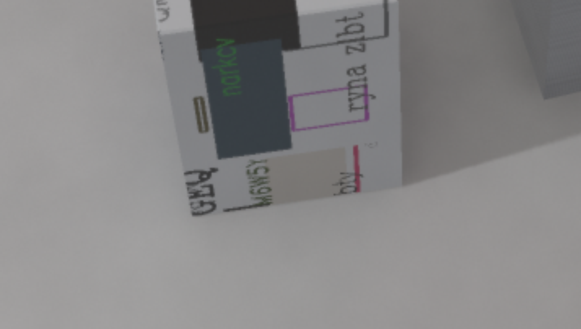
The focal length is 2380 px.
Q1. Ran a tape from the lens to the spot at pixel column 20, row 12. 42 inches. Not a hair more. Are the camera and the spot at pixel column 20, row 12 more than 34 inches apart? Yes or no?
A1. yes

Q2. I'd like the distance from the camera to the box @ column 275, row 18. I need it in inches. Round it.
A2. 35

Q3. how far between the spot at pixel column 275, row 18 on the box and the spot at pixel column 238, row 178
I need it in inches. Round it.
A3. 5

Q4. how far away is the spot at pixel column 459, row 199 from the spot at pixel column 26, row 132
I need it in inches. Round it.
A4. 7

